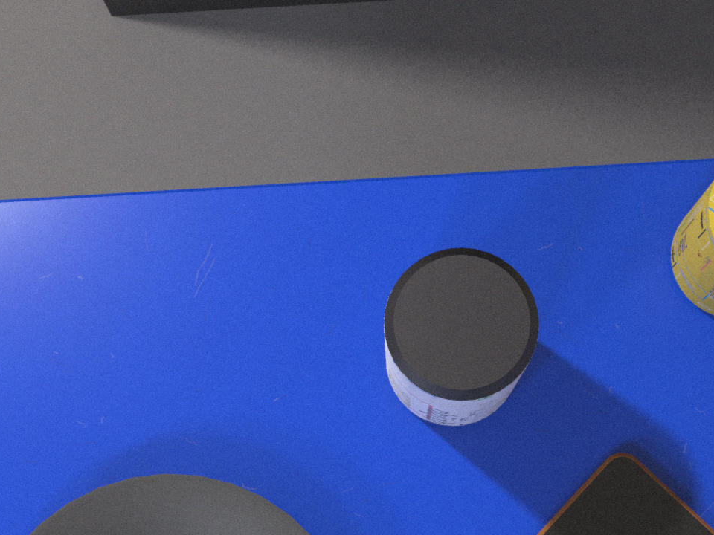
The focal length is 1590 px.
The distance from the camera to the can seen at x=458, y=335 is 0.671m.
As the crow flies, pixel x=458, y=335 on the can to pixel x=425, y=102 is 0.831m.
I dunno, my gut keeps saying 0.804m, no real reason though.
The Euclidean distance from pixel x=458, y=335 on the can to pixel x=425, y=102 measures 0.831m.
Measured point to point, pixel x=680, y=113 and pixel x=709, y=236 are 0.797m apart.
